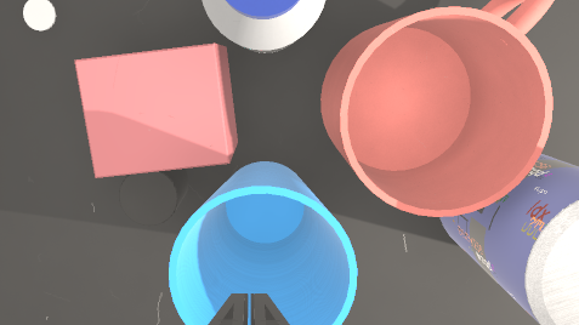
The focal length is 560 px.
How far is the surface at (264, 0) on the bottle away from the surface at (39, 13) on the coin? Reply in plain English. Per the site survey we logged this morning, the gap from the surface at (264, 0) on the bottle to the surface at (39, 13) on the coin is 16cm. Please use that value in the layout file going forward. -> 16cm
